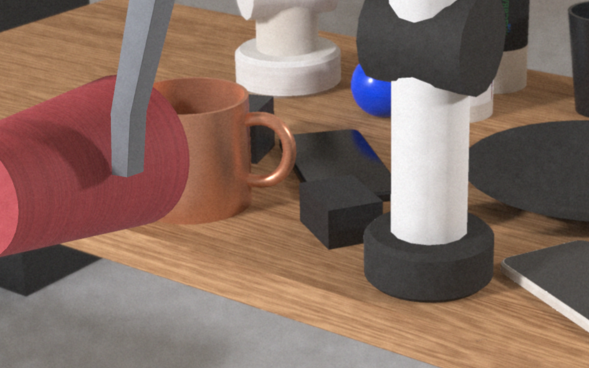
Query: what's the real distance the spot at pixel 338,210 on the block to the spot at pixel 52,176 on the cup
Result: ~44.3 cm
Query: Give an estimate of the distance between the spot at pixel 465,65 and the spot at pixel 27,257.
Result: I'd say 183.5 cm.
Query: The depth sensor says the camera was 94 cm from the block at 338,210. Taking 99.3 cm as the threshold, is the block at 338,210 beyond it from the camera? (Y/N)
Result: N
